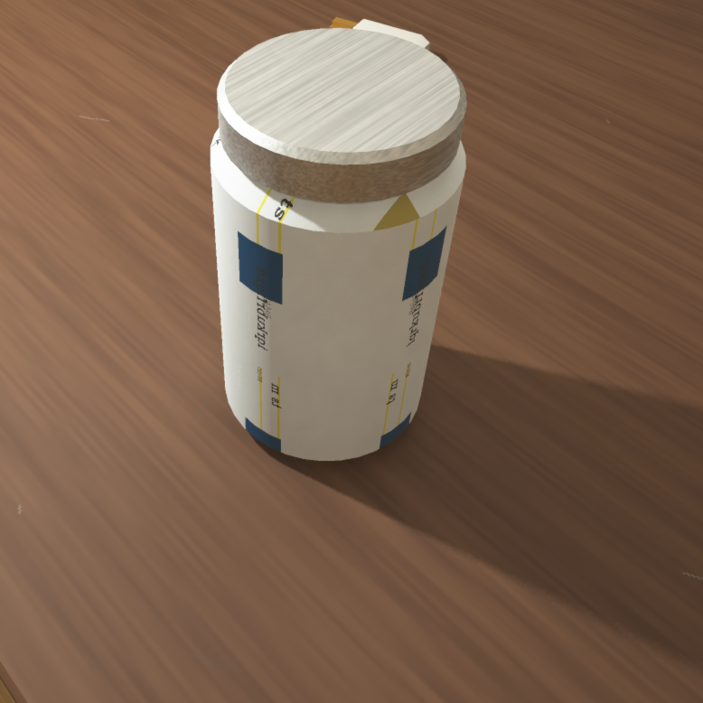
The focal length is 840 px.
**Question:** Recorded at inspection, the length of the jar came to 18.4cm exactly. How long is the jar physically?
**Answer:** 18.4cm.

